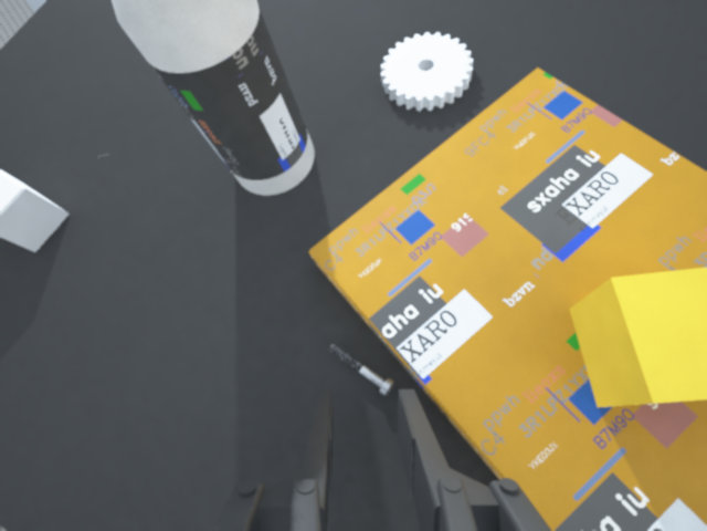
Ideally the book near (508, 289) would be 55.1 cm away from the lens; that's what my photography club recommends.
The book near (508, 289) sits 16.4 cm from the camera.
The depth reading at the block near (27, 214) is 22.1 cm.
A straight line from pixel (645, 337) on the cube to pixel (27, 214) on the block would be 29.6 cm long.
